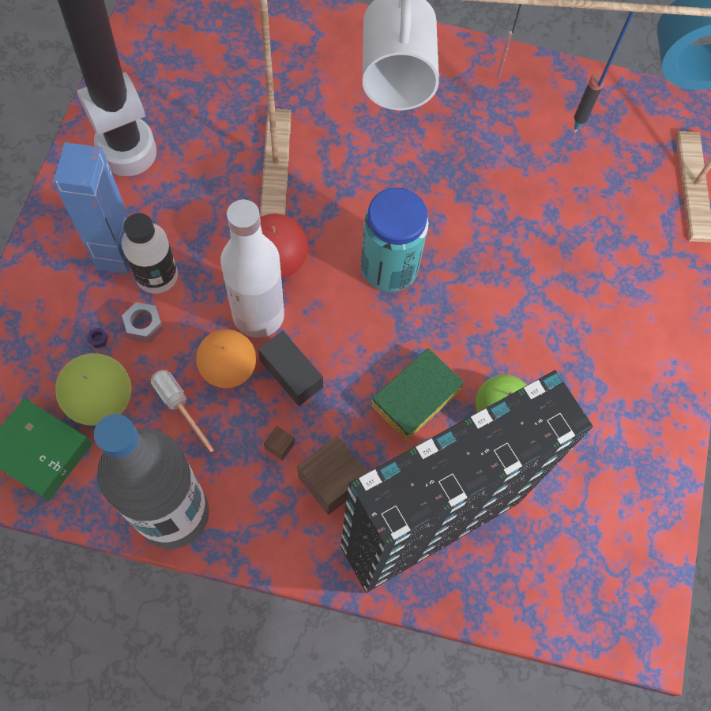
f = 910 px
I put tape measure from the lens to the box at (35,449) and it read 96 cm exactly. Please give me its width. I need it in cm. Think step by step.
Depth: about 96.0 cm, as given
Edge pixels: (0, 425), (71, 471)
Span in the image = sqrt((71 - 0)^2 + (471 - 425)^2) = 85 px
Physical span = depth * span in the image / focal length = 96.0 * 85 / 910 = 9.0 cm
